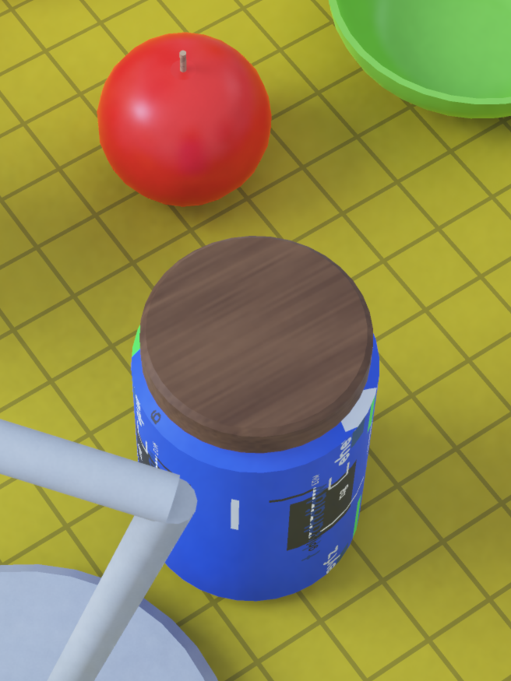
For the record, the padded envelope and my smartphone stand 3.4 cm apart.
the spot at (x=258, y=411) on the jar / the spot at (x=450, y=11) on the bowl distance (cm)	30.3
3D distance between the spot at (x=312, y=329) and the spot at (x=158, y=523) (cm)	18
